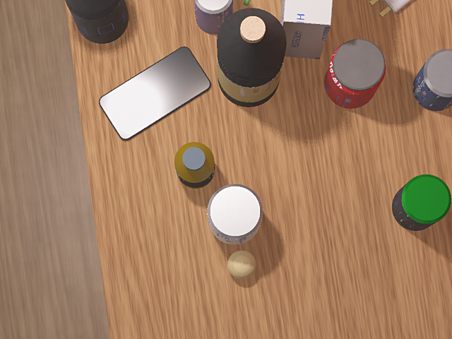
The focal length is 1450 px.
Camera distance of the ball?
~1.98 meters
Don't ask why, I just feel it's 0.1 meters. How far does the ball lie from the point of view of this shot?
~1.98 meters
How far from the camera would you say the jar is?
~1.91 meters
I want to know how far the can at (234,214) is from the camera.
~1.92 meters
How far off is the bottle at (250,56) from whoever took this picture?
~1.79 meters
